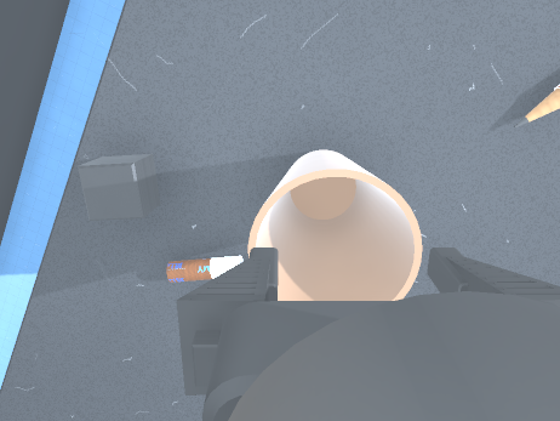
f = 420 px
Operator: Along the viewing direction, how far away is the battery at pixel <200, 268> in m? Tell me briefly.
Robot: I'd say 0.279 metres.
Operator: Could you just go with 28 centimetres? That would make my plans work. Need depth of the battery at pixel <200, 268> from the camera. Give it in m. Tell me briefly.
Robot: The depth is 0.279 metres.
